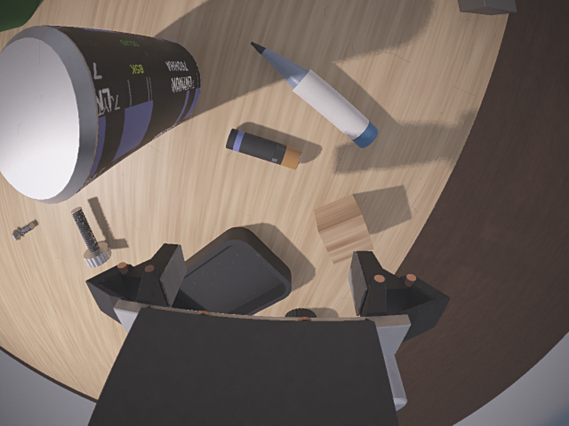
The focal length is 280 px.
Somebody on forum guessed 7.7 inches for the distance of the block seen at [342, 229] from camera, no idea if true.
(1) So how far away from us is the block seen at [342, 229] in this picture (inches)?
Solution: I'd estimate 7.3 inches.
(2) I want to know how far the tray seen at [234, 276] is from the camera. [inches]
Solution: It's 9.6 inches away.
